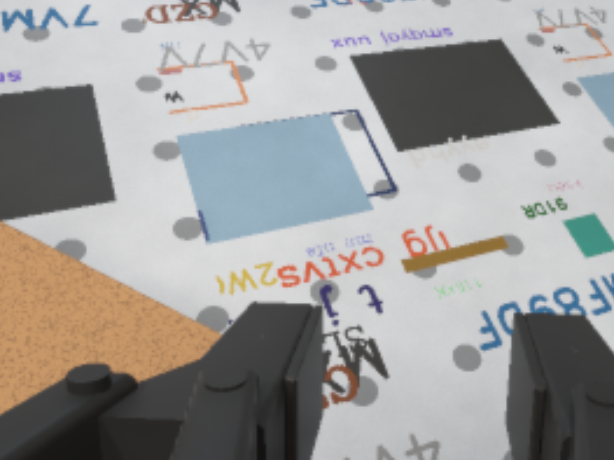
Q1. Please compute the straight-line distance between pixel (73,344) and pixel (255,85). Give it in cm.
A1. About 15.6 centimeters.

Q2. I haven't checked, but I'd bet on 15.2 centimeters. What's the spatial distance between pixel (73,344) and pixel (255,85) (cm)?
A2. About 15.6 centimeters.

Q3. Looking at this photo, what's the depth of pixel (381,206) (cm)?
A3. About 28.5 centimeters.

